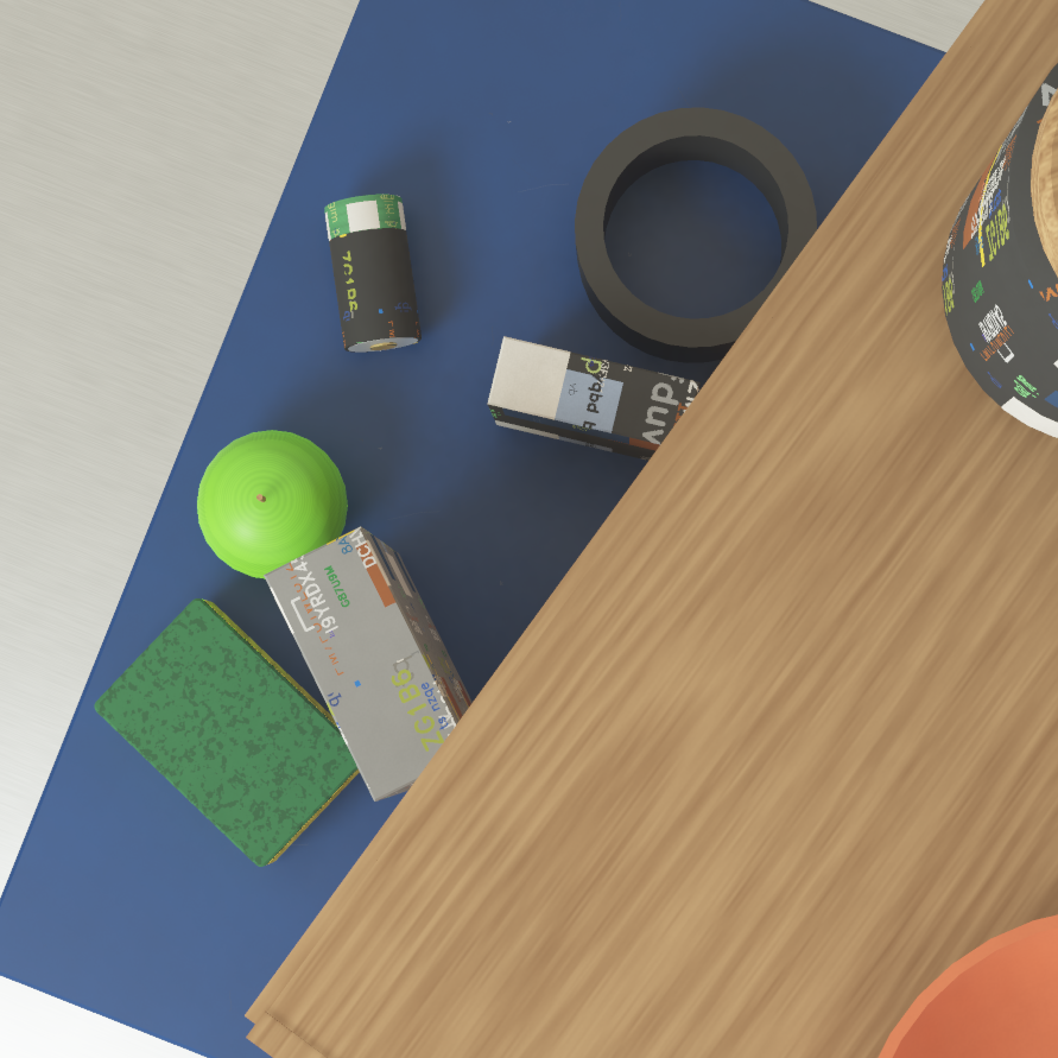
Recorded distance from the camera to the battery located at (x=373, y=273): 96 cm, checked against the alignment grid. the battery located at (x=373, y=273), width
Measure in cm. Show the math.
Distance from the camera = 96.0 cm (your figure)
Opposite edges: (334, 278), (411, 267)
Size in the image = sqrt((411 - 334)**2 + (278 - 267)**2) = 78 px
Focal length ~ 2630 px
Actual size = distance from the camera * size in the image / focal length = 96.0 * 78 / 2630 = 2.8 cm
